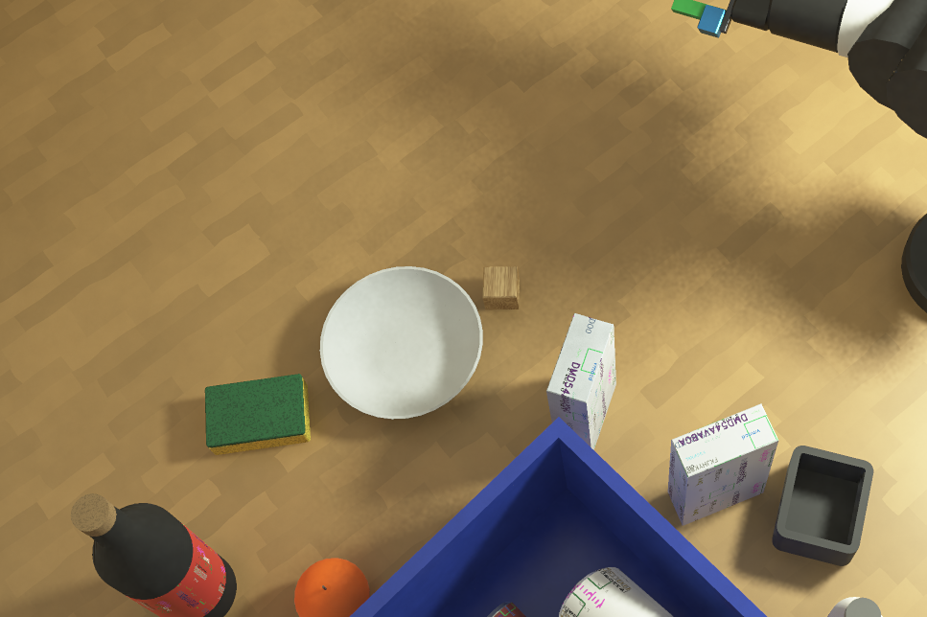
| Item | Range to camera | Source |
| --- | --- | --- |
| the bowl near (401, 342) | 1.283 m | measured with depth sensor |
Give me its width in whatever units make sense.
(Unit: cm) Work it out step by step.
Distance from the camera: about 128.3 cm (your figure)
Endpoints: (320, 342), (482, 342)
Size in pixels = 482 - 320 = 162 px
Focal length: about 1430 px
Physical size = distance from the camera * size in pixels / focal length = 128.3 * 162 / 1430 = 14.5 cm
